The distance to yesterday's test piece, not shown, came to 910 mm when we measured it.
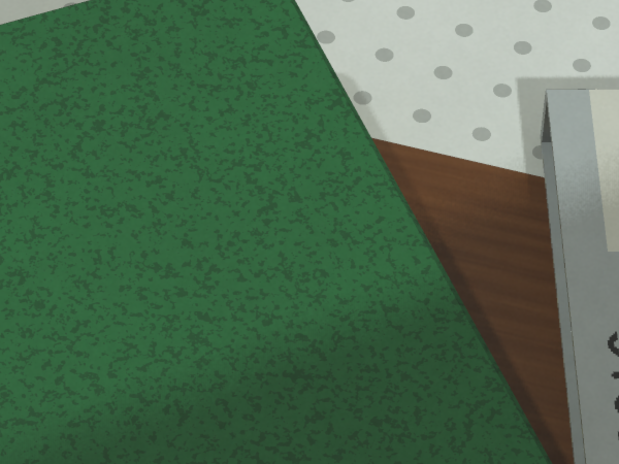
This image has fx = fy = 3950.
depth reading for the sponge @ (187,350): 520 mm
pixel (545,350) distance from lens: 556 mm
